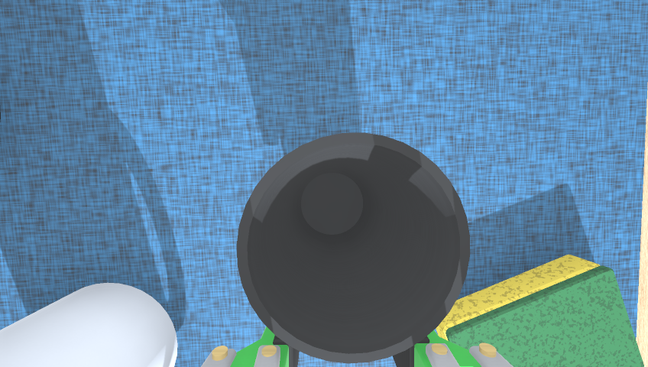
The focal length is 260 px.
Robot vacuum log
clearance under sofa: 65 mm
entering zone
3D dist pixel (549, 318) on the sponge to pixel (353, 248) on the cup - 130 mm
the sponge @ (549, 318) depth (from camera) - 157 mm
